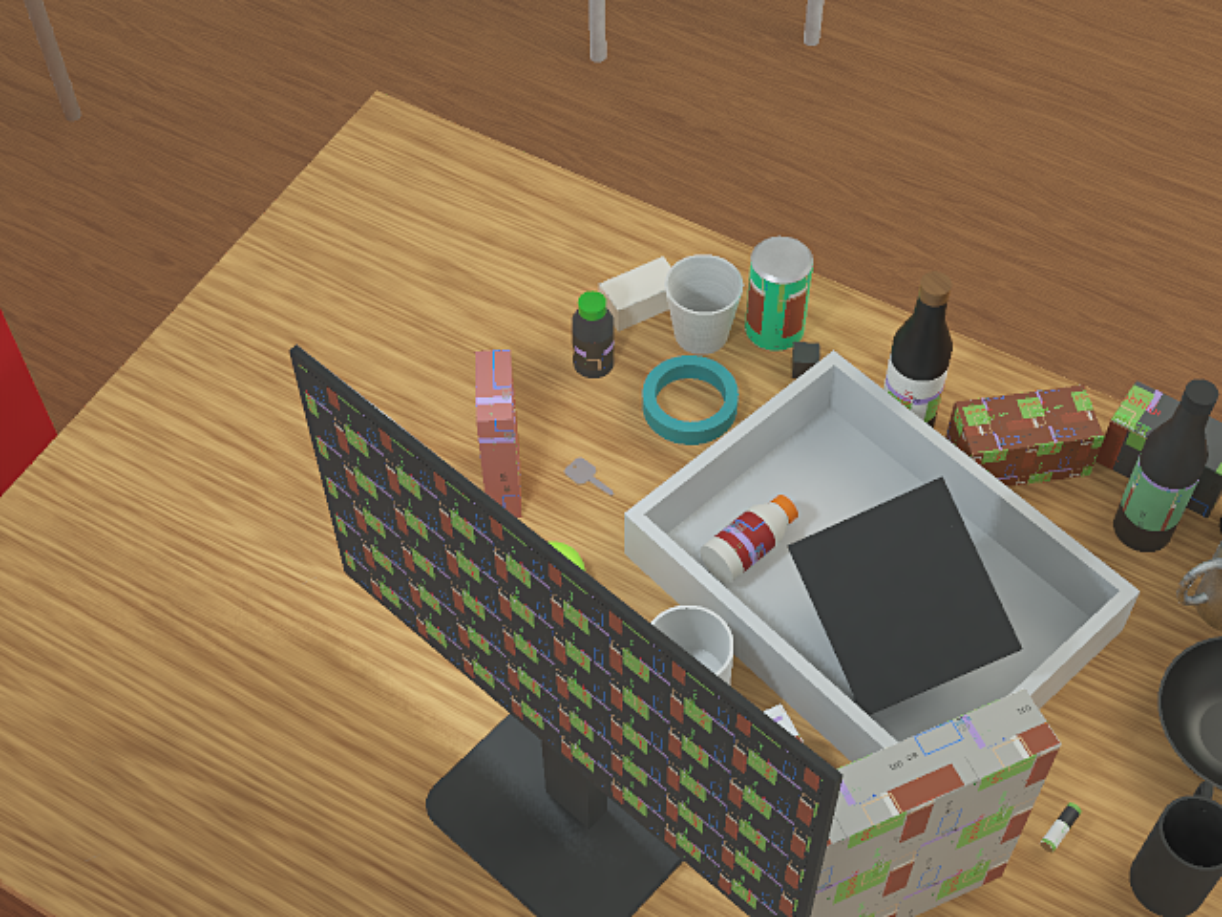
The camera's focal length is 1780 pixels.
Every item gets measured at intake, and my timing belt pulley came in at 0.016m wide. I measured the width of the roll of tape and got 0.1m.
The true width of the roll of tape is 0.1m.
